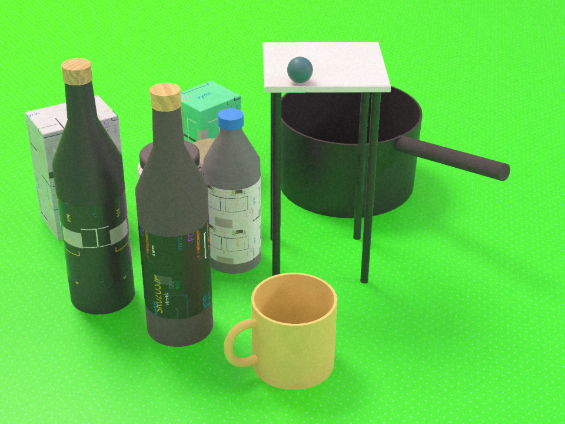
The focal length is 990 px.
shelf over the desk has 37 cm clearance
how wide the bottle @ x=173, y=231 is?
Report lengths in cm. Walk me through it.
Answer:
Depth ≈ 103.6 cm
Edge pixels: (137, 216), (208, 213)
Size in the image = √((208 − 137)² + (216 − 213)²) = 71 px
Physical size = depth × size in the image / focal length = 103.6 × 71 / 990 = 7.4 cm
